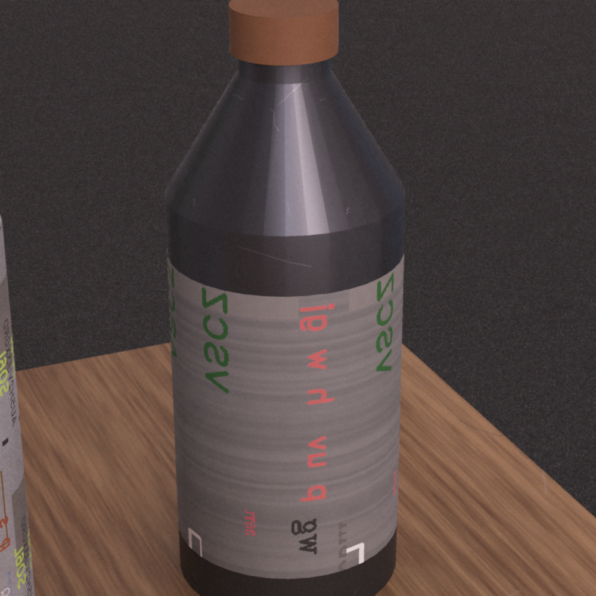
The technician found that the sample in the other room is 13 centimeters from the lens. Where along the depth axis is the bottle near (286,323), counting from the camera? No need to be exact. Approx. 44 centimeters.
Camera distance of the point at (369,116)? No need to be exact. Approx. 308 centimeters.
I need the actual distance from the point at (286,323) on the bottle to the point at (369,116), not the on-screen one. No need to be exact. Approx. 267 centimeters.
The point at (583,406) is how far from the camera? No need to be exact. Approx. 202 centimeters.
